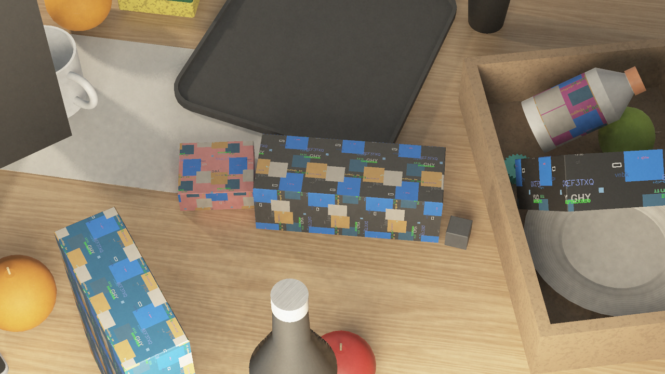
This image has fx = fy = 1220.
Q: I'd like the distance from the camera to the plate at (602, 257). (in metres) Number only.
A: 1.334
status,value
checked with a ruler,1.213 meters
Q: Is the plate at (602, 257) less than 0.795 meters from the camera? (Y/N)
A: N.
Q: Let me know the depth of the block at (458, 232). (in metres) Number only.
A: 1.212
